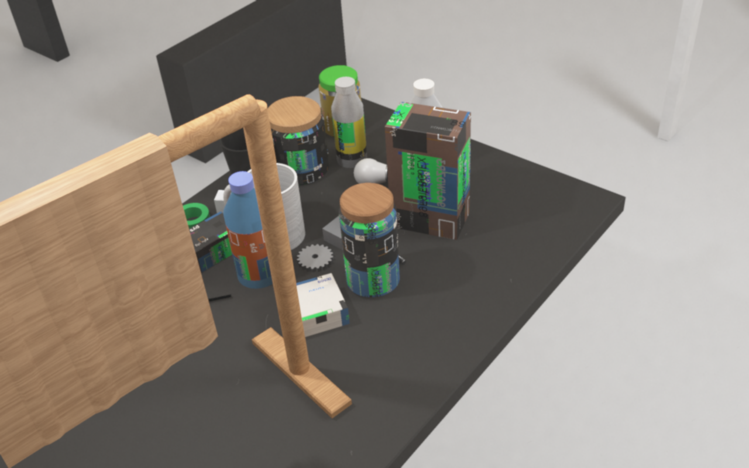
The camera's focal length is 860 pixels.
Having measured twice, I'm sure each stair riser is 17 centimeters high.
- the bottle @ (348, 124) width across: 5 centimeters
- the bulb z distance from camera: 129 centimeters
